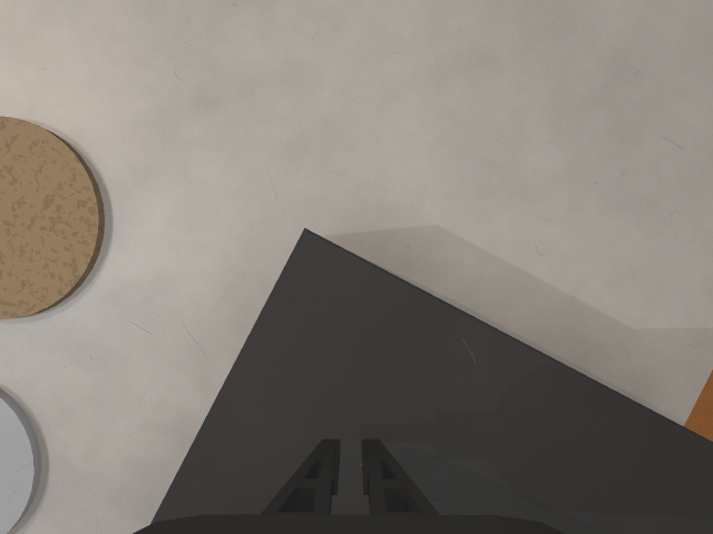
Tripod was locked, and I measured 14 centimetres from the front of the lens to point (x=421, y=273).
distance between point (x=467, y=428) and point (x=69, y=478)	16.1 centimetres
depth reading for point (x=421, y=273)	14 centimetres
